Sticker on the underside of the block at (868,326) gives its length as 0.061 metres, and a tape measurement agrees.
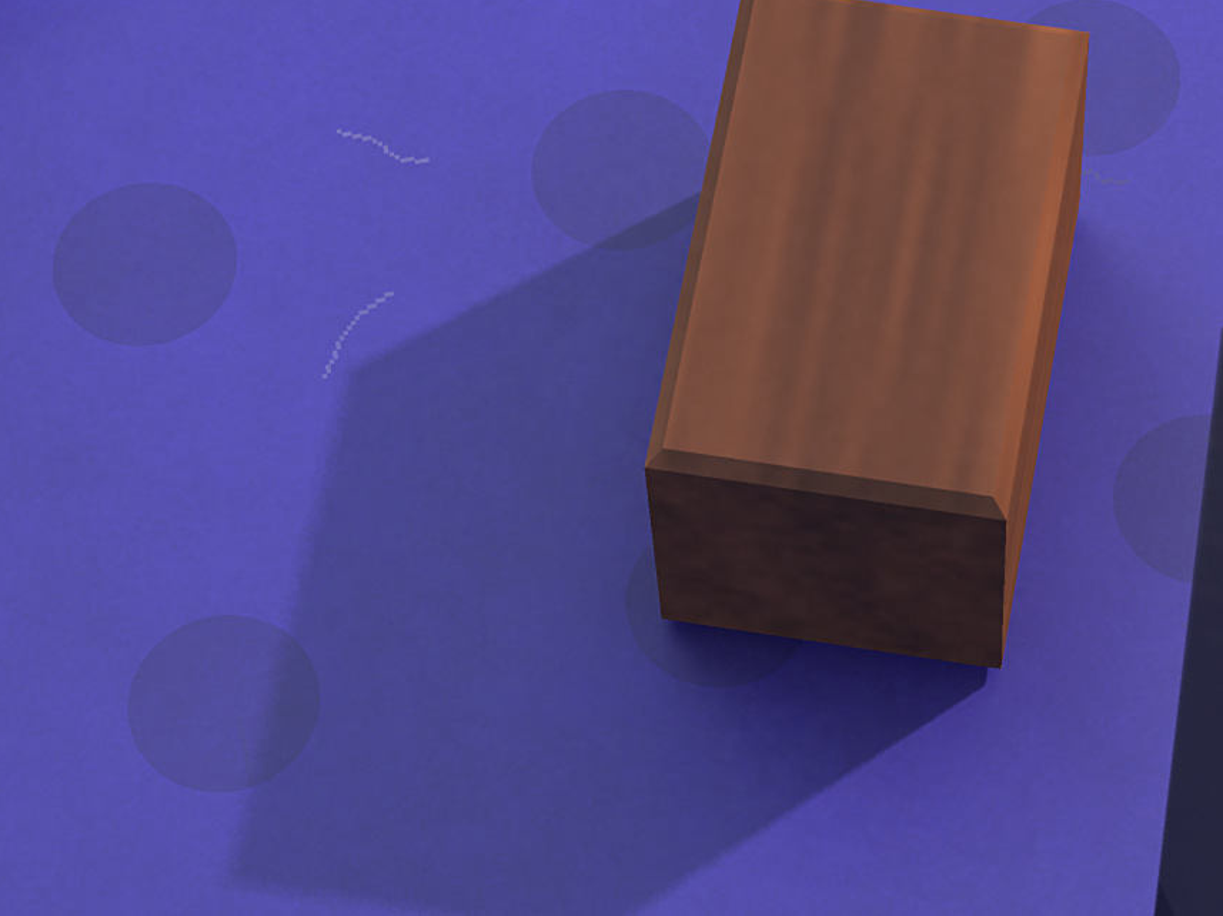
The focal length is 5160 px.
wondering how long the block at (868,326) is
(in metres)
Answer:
0.061 metres
